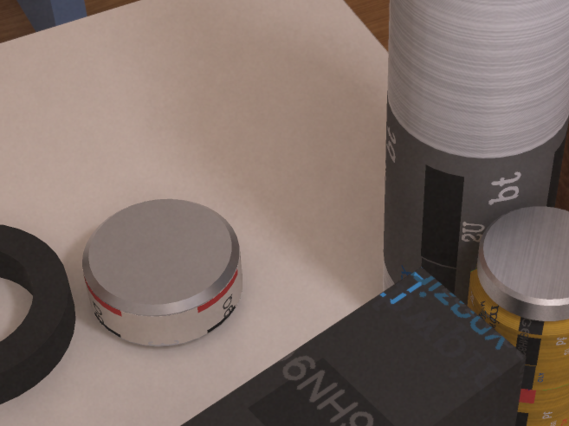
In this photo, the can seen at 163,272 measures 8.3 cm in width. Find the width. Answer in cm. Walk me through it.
Real size = 8.3 cm (as stated)
There's nothing to calculate: the width is 8.3 cm.
